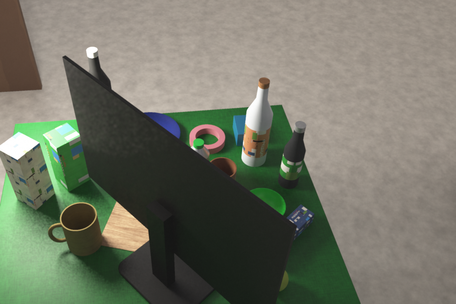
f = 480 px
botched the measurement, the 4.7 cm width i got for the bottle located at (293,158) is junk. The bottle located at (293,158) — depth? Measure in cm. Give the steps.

True span ≈ 5.8 cm
Edges: (283, 152), (304, 157)
Apparent span = √((304 - 283)² + (157 - 152)²) = 22 px
Depth = focal length × true span / apparent span = 480 × 5.8 / 22 = 126.5 cm
